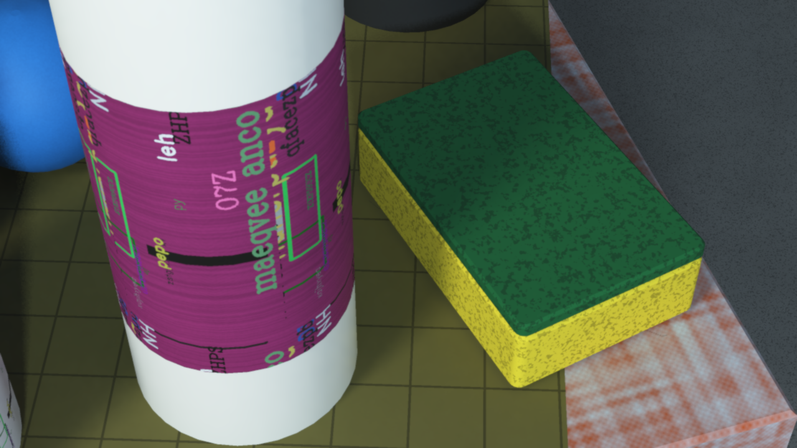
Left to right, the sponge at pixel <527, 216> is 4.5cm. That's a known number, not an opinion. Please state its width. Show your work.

True size = 4.5 cm (your figure)
Answer: 4.5 cm
